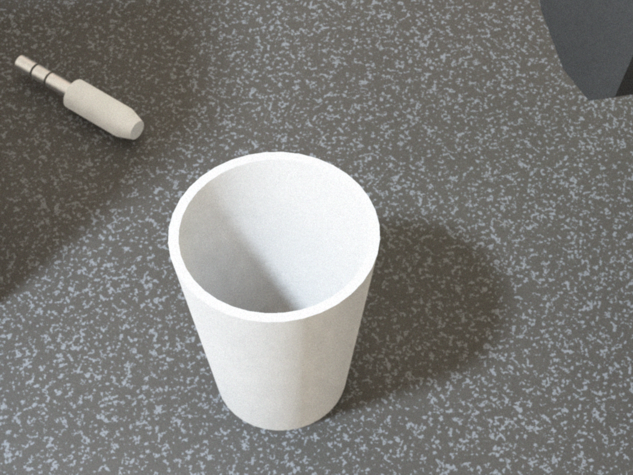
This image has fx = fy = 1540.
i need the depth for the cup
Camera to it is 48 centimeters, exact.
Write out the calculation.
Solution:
Depth = 48.0 cm (as stated)
Answer: 48.0 cm
